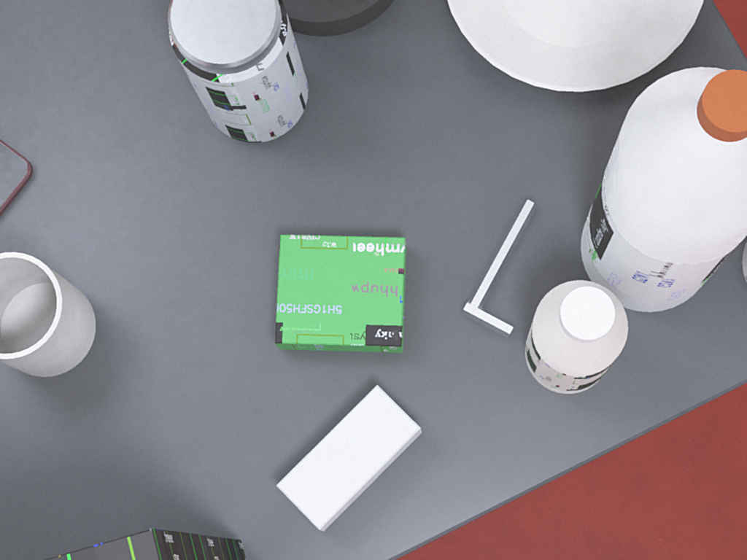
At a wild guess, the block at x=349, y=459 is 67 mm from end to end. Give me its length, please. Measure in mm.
~90 mm
